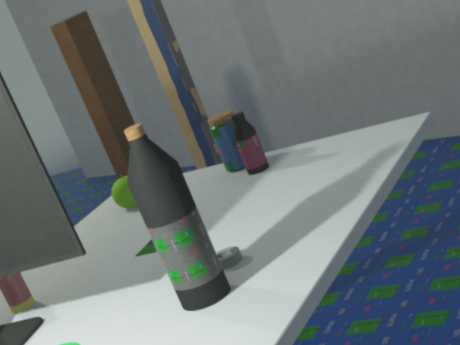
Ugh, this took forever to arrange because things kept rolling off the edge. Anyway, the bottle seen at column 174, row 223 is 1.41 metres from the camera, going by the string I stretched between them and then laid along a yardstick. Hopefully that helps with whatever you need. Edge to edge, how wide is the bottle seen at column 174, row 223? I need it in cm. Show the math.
Depth ≈ 141.0 cm (your figure)
Endpoints: (146, 226), (195, 205)
Size in pixels = √((195 − 146)² + (226 − 205)²) = 53 px
Focal length ≈ 890 px
Physical size = depth × size in pixels ÷ focal length = 141.0 × 53 ÷ 890 = 8.4 cm
